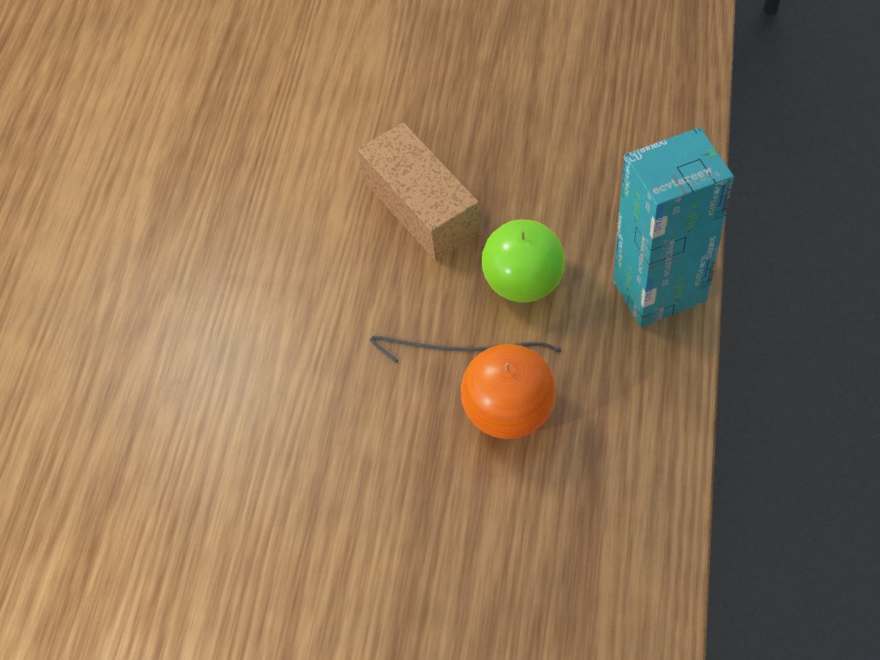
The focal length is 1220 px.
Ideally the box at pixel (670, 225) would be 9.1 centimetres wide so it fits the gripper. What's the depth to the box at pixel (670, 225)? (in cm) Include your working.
Real size ≈ 9.1 cm
Edge pixels: (619, 222), (721, 231)
Apparent size = √((721 − 619)² + (231 − 222)²) = 102 px
Depth = focal length × real size / apparent size = 1220 × 9.1 / 102 = 108.8 cm
